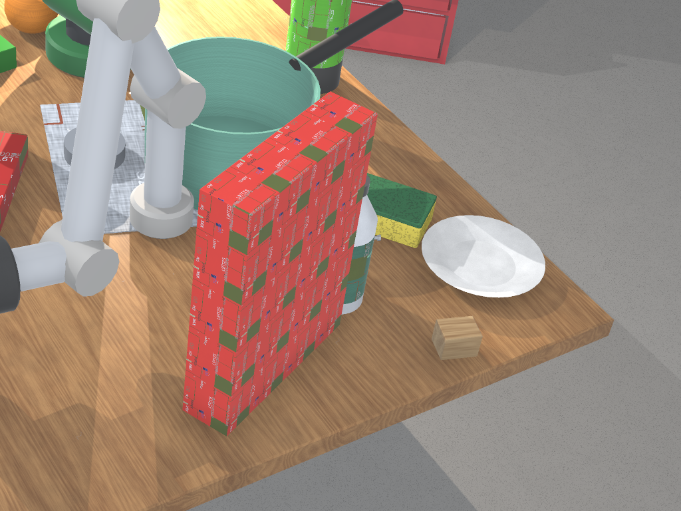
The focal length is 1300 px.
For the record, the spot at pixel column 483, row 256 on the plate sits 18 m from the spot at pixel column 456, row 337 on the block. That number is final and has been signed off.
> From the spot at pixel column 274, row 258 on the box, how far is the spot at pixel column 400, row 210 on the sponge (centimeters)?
I'd say 36.4 centimeters.
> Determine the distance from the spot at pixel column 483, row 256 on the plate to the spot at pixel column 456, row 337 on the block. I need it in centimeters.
Roughly 17.6 centimeters. The 18 m figure must have the wrong number or unit.
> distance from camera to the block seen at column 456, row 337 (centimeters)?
I'd say 134 centimeters.
